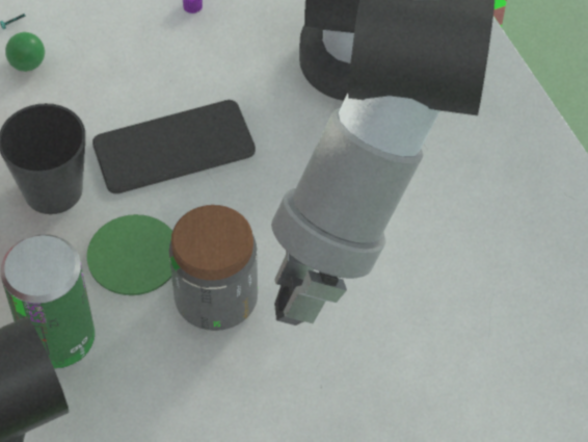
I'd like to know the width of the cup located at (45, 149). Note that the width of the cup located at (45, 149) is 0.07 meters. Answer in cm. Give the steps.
Actual span ≈ 7.0 cm, as given
No estimate is needed, so the answer is 7.0 cm.
